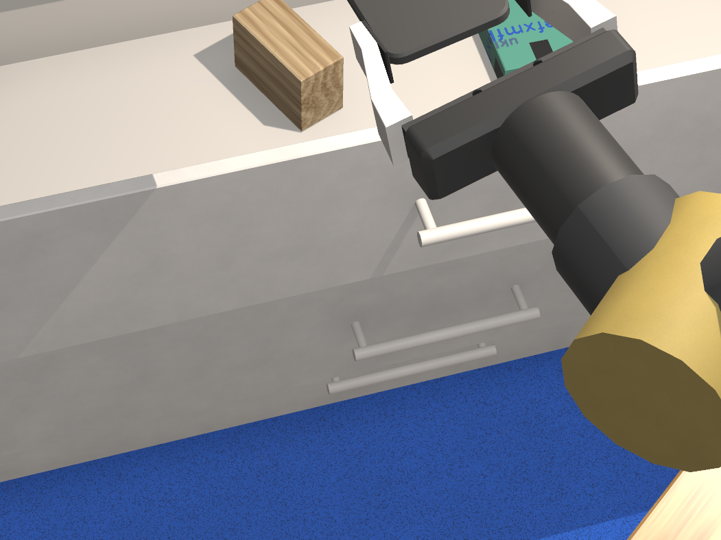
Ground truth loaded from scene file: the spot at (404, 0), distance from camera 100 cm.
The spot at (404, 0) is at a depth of 100 cm.
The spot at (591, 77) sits 93 cm from the camera.
